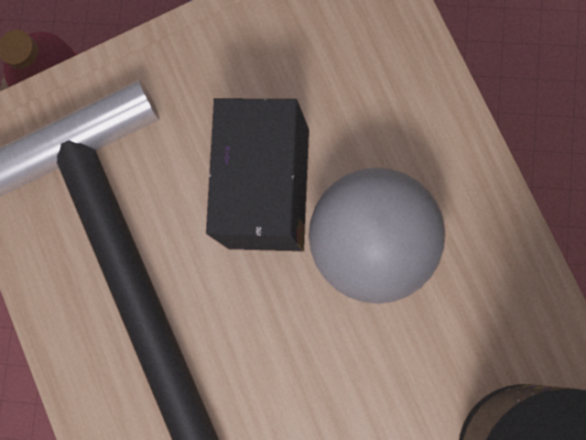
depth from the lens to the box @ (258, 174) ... 498 millimeters.
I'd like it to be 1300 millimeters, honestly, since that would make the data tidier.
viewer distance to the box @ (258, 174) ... 498 millimeters.
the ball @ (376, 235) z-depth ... 477 millimeters.
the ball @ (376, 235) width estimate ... 72 millimeters.
